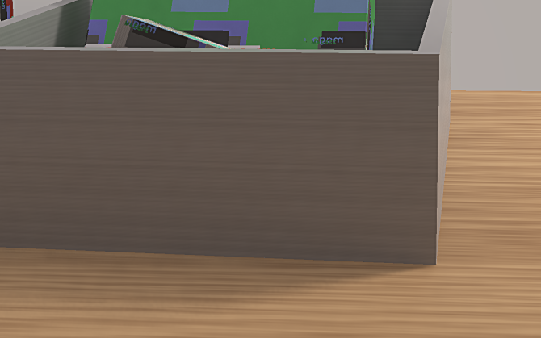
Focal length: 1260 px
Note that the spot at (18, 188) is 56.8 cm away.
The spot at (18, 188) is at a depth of 56.8 cm.
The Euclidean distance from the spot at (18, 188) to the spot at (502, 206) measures 24.1 cm.
